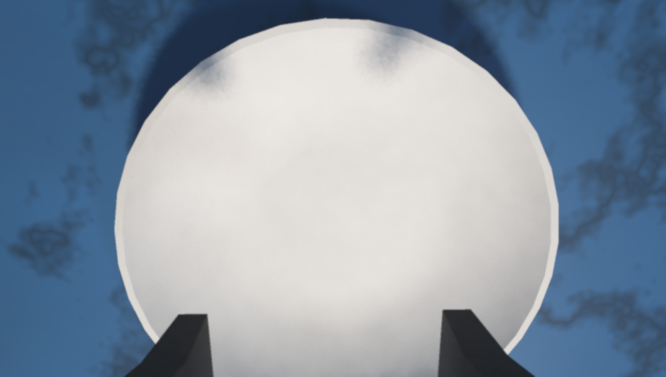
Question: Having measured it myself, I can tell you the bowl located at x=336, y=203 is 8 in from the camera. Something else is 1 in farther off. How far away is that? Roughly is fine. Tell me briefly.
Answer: It works out to 9 in.

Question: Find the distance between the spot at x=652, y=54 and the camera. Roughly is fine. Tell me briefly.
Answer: That's 7 in.

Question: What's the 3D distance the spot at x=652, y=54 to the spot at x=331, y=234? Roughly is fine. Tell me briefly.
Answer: I get 6 in.

